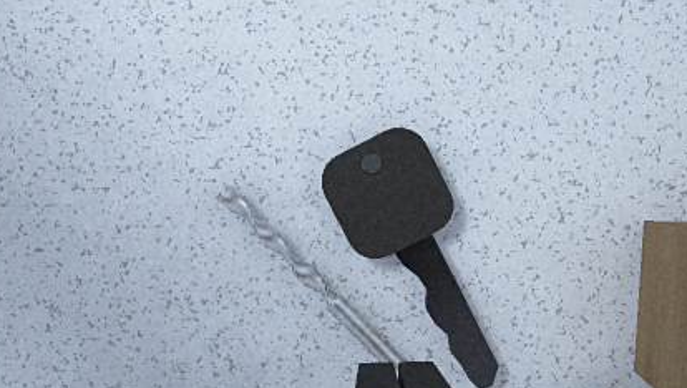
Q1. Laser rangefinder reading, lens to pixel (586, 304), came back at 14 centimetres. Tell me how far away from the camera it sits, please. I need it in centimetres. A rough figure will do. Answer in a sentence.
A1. The range from the camera to pixel (586, 304) is 14 centimetres.

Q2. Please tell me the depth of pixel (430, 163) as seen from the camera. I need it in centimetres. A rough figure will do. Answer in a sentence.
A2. Pixel (430, 163) sits 13 centimetres from the camera.

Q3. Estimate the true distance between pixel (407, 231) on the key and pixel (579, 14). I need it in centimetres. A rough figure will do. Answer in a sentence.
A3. The vector from pixel (407, 231) on the key to pixel (579, 14) has a length of 5 centimetres.

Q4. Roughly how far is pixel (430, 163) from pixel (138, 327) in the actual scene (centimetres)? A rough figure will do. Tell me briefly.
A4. Straight-line distance, pixel (430, 163) to pixel (138, 327): 6 centimetres.

